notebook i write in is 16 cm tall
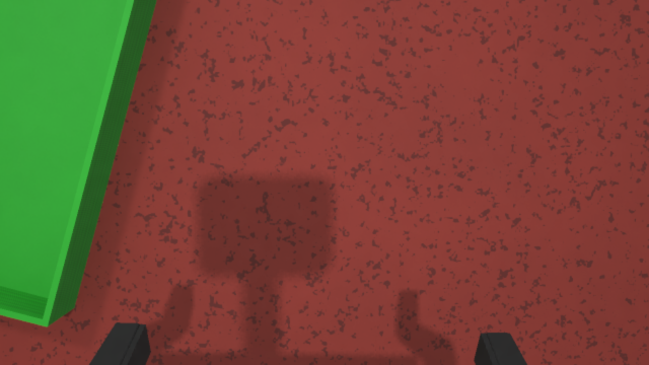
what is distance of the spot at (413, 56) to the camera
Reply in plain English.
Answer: Roughly 21.3 cm.
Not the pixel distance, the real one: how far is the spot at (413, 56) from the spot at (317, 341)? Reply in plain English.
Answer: Roughly 13.6 cm.
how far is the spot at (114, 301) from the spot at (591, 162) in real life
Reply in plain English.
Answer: ~22.5 cm
